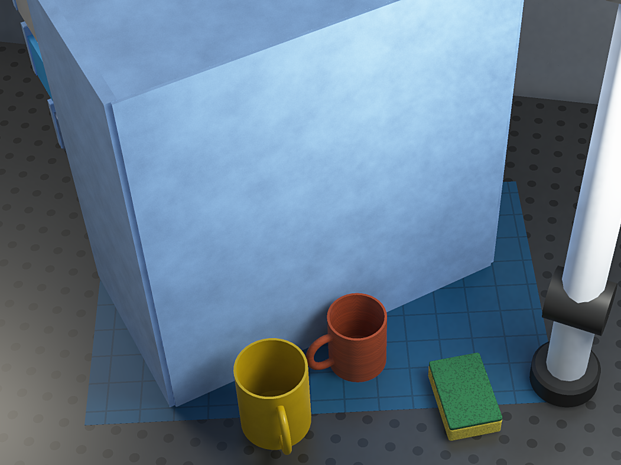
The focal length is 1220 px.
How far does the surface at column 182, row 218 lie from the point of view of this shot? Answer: 131 cm.
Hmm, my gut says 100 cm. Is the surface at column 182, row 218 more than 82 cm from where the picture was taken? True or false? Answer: True.
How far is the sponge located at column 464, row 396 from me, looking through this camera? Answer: 149 cm.
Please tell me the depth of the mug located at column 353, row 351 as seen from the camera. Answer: 150 cm.
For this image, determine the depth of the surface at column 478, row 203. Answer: 156 cm.
